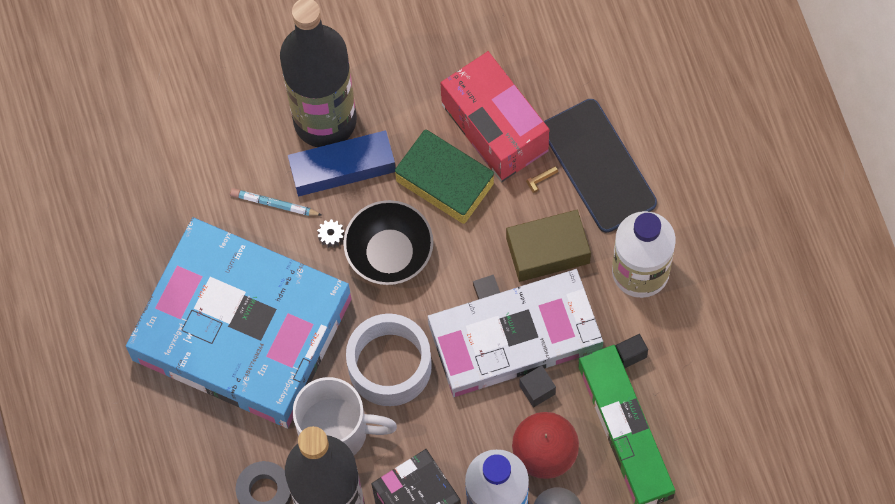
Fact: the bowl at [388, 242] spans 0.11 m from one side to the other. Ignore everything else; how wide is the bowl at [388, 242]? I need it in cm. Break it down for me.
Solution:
Actual size = 11.0 cm, as given
So the width is 11.0 cm.
